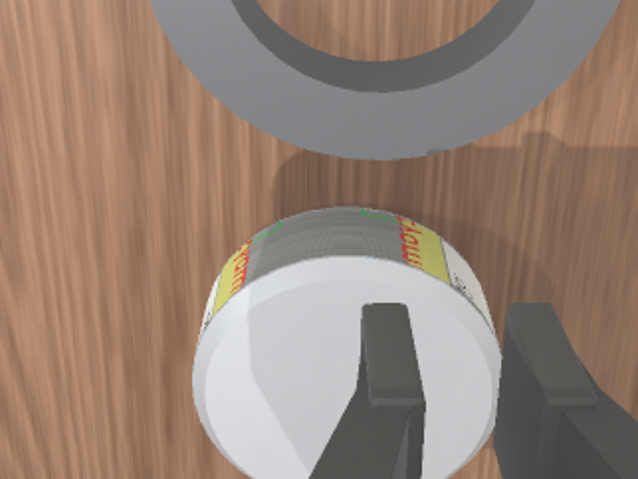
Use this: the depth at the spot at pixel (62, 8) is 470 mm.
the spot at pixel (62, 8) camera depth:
470 mm
